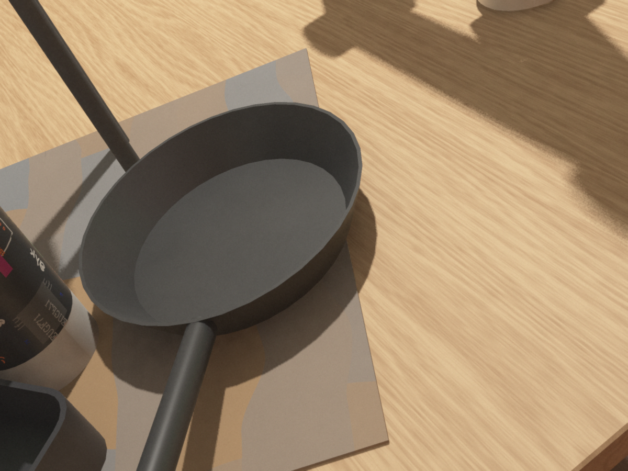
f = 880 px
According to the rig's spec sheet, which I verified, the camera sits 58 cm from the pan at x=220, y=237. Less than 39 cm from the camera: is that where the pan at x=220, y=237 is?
no

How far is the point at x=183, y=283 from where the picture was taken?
56.2 cm

